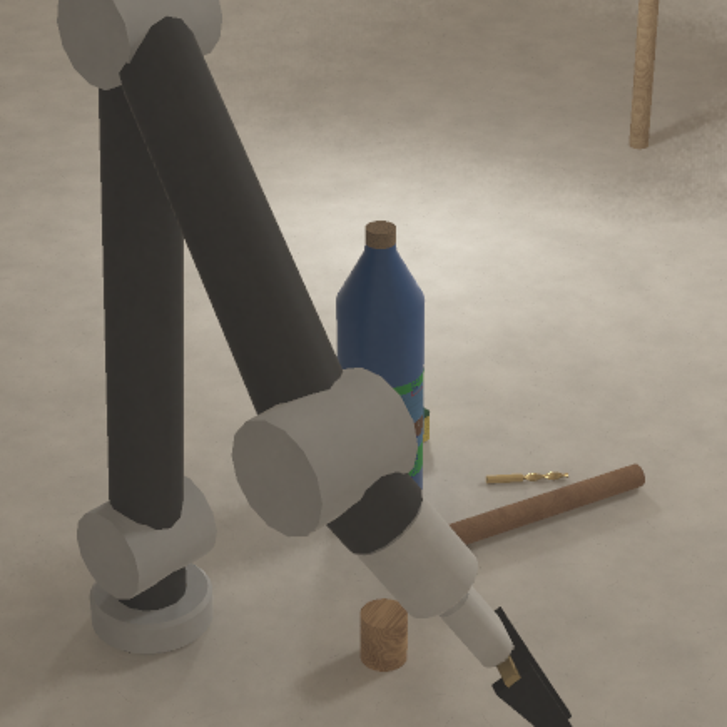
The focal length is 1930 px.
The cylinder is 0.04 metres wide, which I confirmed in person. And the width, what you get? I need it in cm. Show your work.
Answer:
True size ~ 4.0 cm, as given
Answer: 4.0 cm
